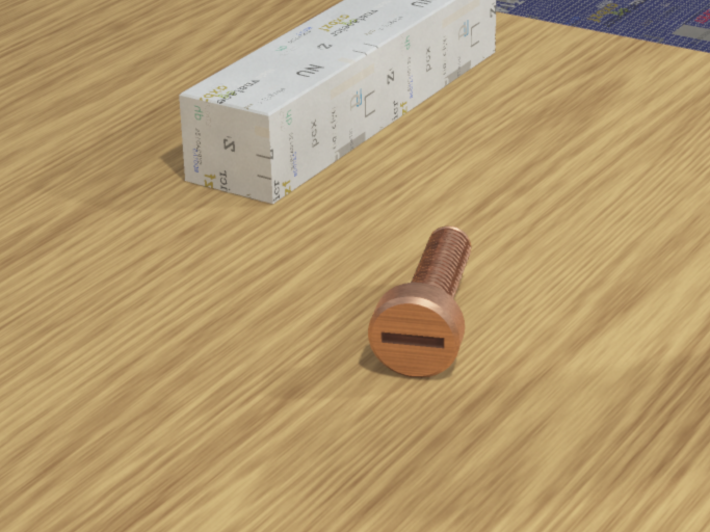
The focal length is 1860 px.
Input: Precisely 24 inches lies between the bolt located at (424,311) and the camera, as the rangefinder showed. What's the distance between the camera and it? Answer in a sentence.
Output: That's given as 24 inches.
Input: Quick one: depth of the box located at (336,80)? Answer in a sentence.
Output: That's 30 inches.
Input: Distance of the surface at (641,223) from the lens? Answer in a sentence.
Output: It's 28.4 inches away.
